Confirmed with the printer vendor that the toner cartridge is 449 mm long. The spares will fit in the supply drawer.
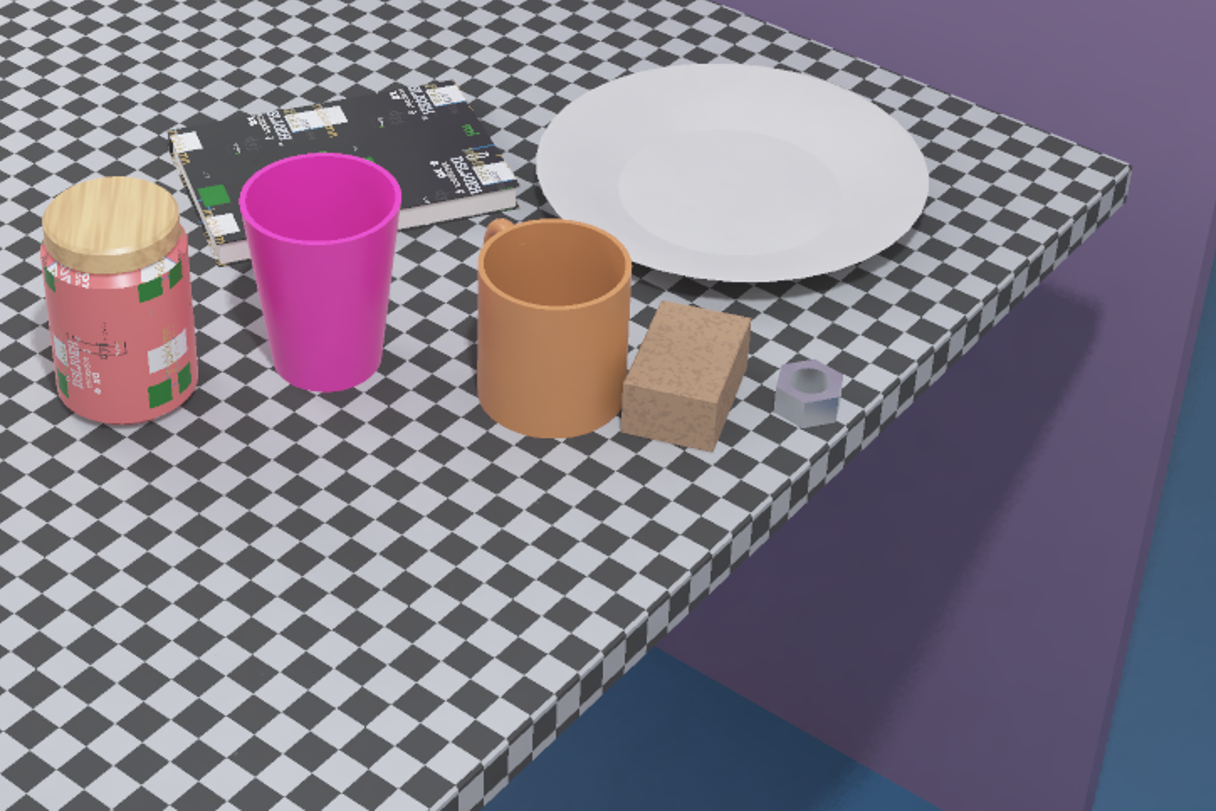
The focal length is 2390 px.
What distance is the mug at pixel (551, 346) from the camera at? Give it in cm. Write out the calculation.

Actual size ≈ 7.5 cm
Edge pixels: (477, 328), (628, 328)
Size in pixels = 628 - 477 = 151 px
Depth = focal length * actual size / size in pixels = 2390 * 7.5 / 151 = 118.7 cm
